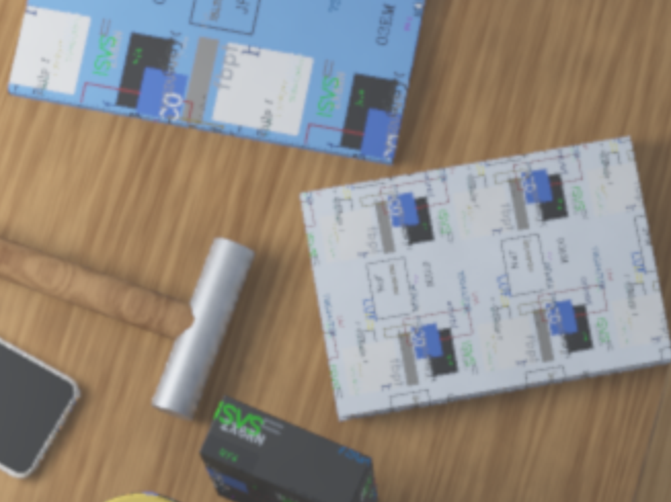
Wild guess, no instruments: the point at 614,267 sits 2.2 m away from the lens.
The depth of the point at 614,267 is 2.22 m.
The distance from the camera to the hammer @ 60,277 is 2.22 m.
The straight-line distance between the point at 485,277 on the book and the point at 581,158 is 0.1 m.
